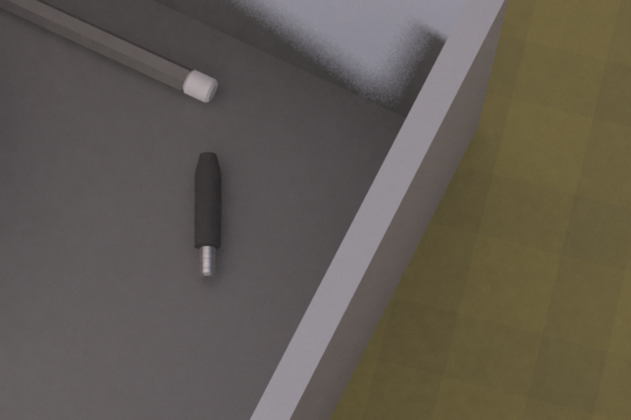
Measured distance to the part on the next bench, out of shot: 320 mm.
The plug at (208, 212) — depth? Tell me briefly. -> 688 mm, roughly.
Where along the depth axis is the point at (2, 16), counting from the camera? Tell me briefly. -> 720 mm from the camera.
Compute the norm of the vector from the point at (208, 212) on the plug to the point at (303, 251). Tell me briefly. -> I'd say 36 mm.
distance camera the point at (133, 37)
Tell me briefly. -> About 718 mm from the camera.
